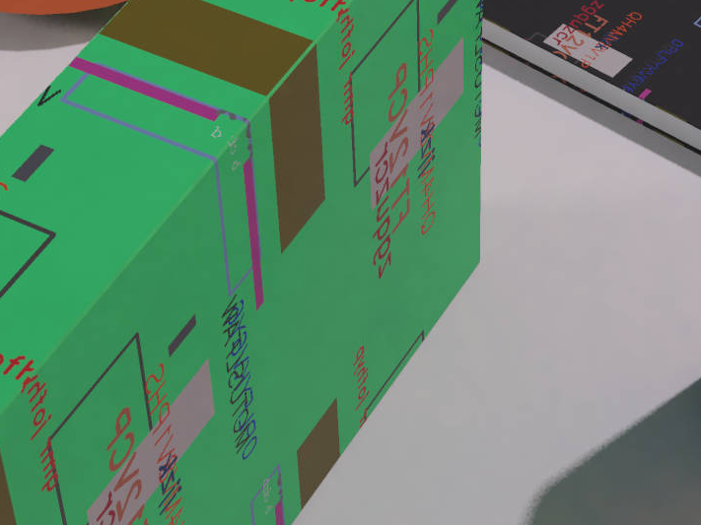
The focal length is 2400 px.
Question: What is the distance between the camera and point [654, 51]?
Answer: about 96.6 centimeters

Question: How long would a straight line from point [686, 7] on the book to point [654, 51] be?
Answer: about 3.1 centimeters

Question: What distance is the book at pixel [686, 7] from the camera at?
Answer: about 98.4 centimeters

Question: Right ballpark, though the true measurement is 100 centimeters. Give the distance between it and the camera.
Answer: 100 centimeters

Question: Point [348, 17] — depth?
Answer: about 73 centimeters

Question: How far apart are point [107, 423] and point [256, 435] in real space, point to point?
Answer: about 11 centimeters

